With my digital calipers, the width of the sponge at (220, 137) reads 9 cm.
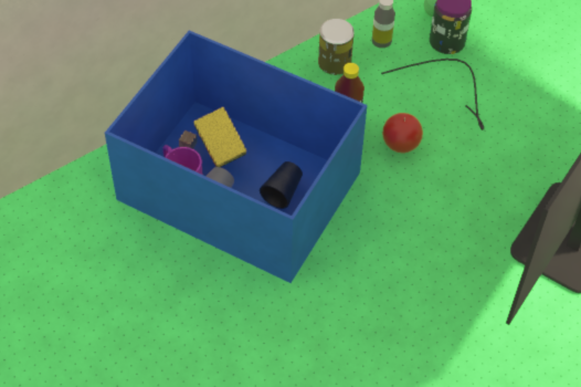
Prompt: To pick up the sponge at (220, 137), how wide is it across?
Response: 9 cm.

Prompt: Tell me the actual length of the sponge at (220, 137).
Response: Around 14 cm.

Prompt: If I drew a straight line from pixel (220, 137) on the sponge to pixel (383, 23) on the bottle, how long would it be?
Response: Around 63 cm.

